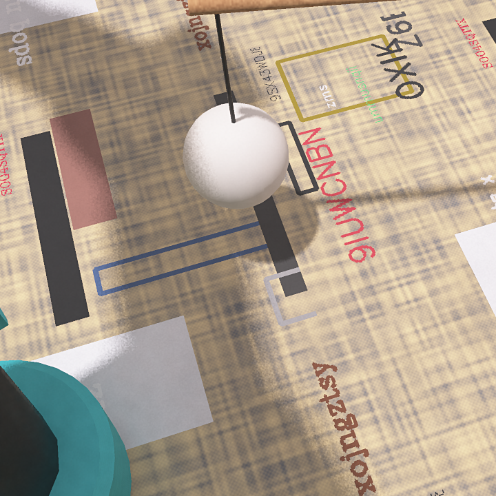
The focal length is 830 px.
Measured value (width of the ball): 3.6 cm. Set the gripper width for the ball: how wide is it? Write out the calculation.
Real size = 3.6 cm (from the question)
Answer: 3.6 cm
